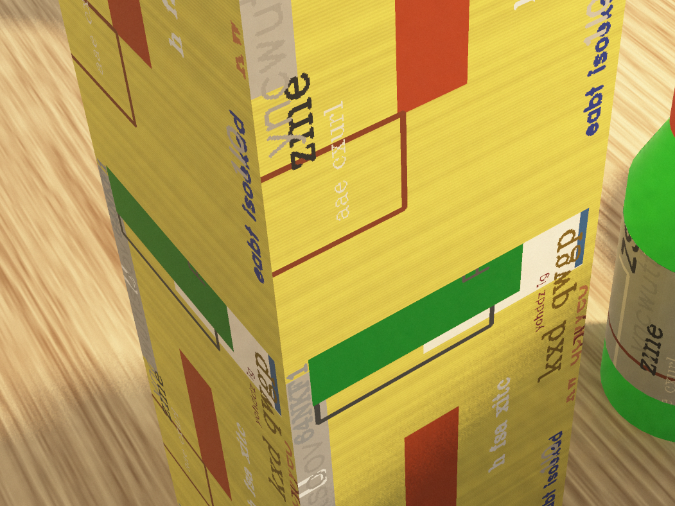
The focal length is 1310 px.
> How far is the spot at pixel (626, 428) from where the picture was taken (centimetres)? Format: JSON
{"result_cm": 34.9}
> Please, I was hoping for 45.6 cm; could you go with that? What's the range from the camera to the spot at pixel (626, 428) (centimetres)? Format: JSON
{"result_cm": 34.9}
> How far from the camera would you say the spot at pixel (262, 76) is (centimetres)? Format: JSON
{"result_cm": 16.8}
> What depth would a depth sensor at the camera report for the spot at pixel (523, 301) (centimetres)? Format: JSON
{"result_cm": 23.7}
